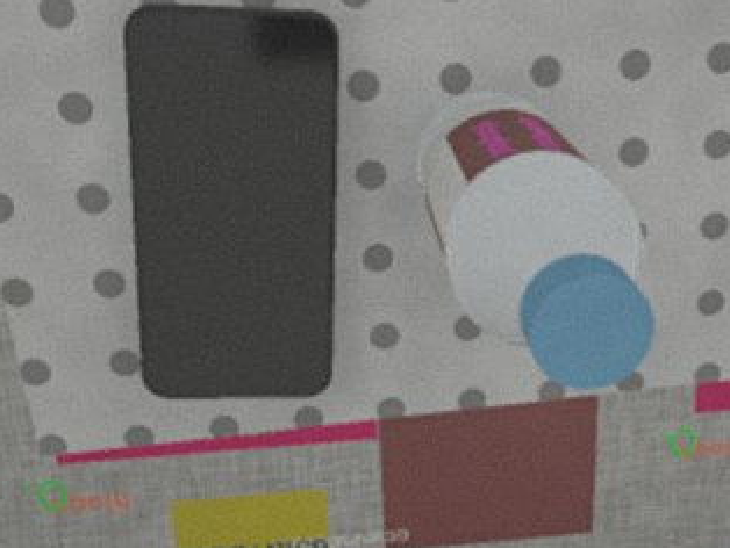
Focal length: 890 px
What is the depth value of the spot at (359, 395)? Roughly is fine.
38 centimetres

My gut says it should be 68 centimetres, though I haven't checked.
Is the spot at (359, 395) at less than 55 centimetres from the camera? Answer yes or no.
yes

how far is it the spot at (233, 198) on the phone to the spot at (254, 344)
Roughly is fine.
6 centimetres

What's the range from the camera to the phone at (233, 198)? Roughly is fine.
34 centimetres

